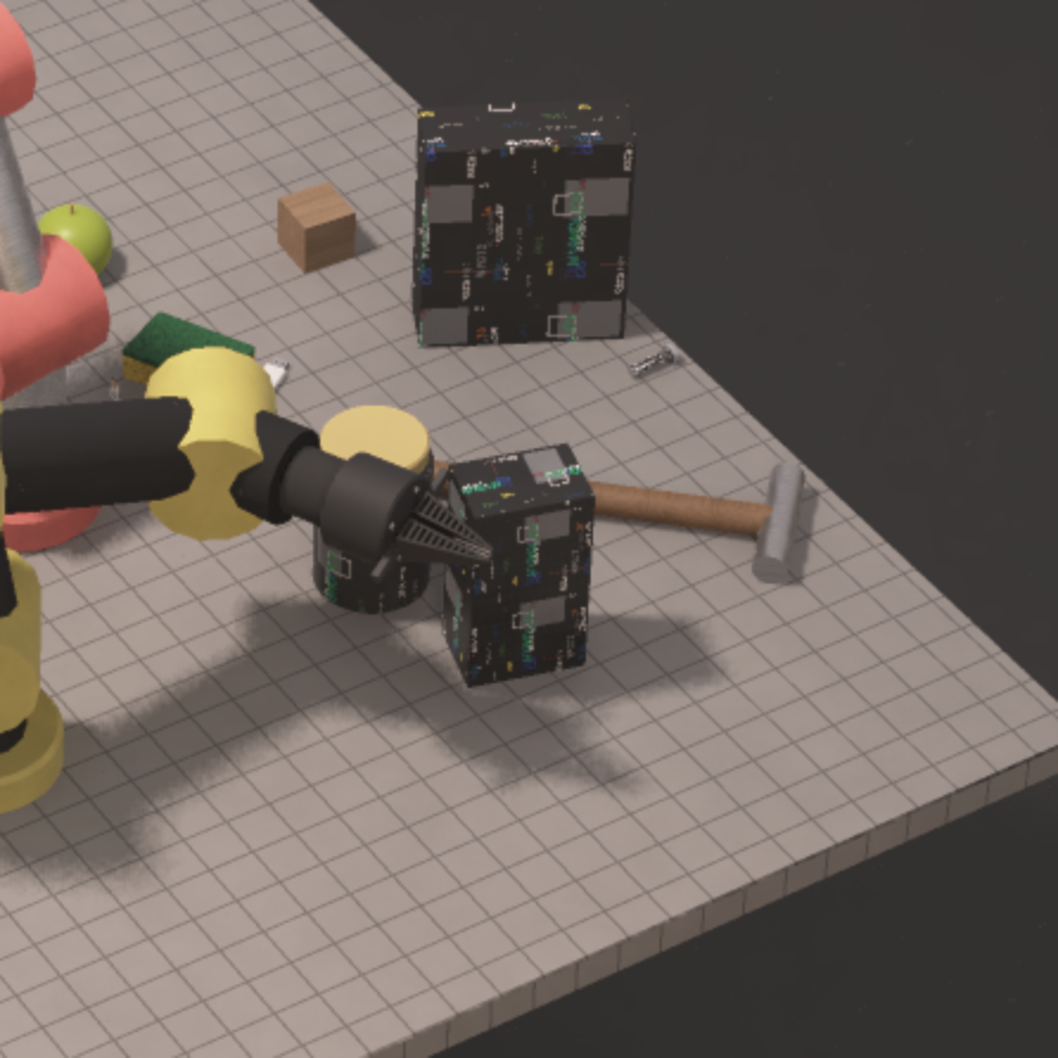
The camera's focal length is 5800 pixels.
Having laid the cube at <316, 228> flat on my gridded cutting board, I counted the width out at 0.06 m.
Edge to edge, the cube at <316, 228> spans 0.06 m.
